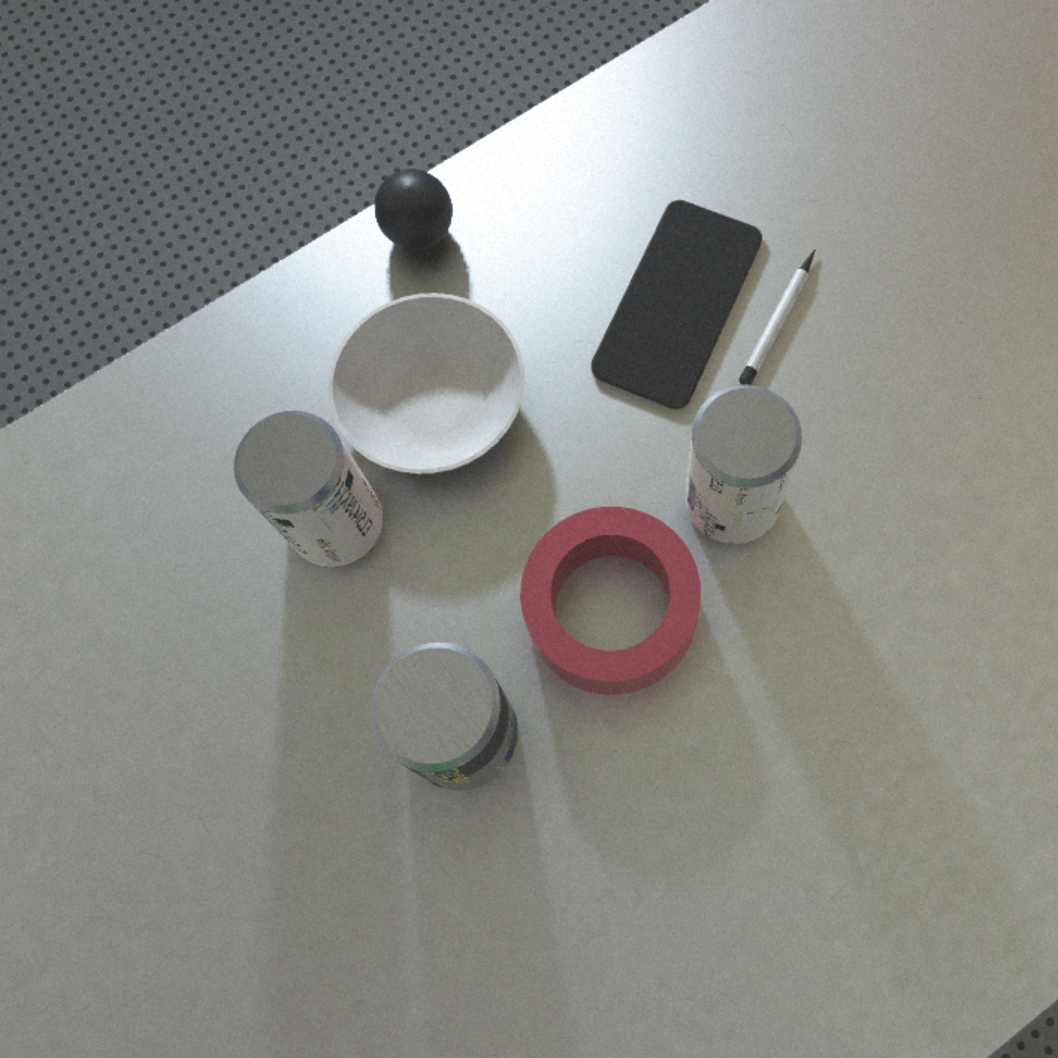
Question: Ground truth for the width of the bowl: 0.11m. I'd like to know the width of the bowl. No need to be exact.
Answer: 0.11m

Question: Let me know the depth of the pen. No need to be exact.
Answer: Approx. 0.71m

